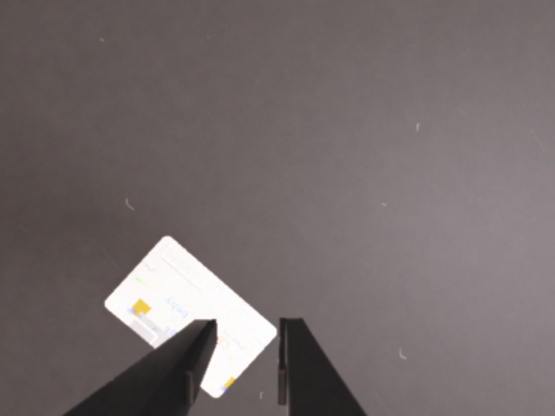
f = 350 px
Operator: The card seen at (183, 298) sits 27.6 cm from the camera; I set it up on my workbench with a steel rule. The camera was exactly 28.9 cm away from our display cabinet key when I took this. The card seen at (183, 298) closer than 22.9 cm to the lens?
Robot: nope
